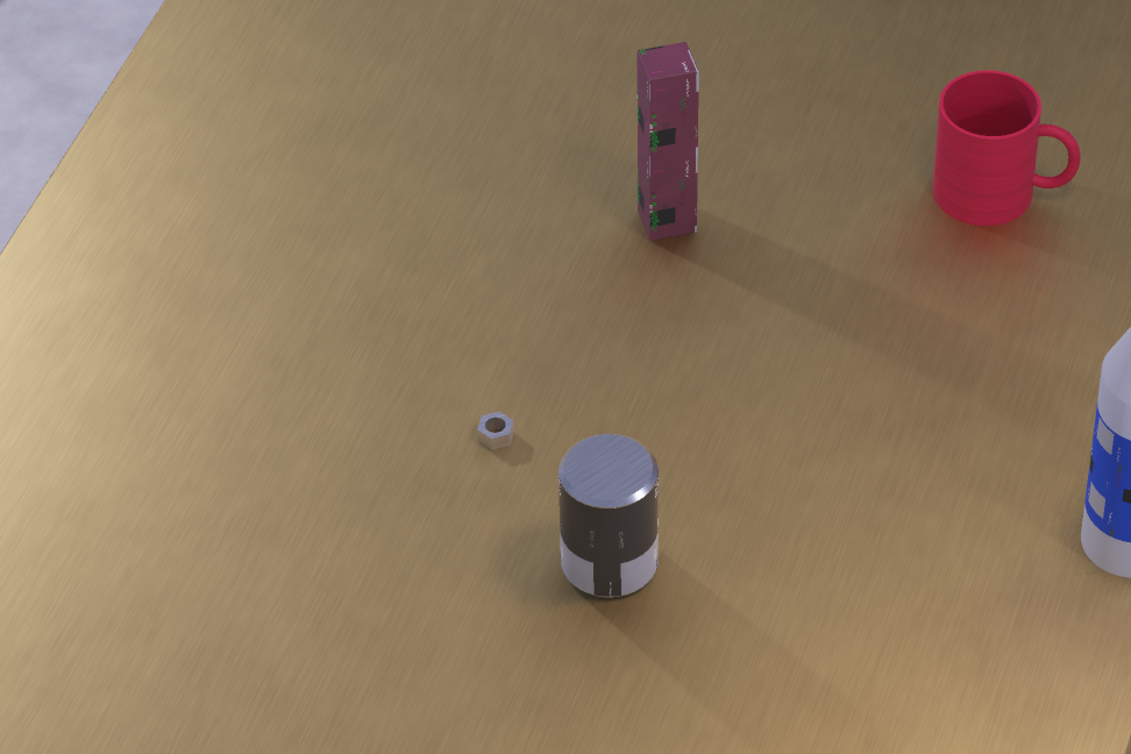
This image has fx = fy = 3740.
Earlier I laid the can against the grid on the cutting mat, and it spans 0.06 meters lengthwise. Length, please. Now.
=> 0.06 meters
